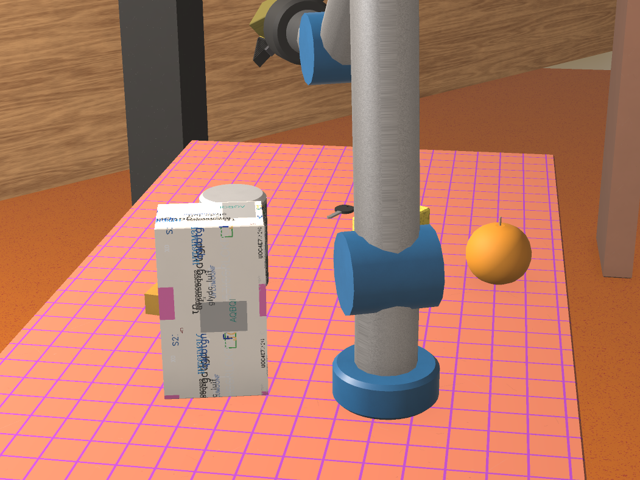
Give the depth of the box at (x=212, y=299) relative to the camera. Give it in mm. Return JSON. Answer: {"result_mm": 1049}
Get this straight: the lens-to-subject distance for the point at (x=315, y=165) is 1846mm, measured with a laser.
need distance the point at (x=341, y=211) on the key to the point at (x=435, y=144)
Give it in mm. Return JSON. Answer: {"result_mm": 3207}
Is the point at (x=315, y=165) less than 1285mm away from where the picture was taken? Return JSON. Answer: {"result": false}
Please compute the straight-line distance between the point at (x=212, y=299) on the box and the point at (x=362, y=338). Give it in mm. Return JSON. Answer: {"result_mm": 147}
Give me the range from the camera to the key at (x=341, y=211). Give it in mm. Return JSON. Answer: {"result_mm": 1638}
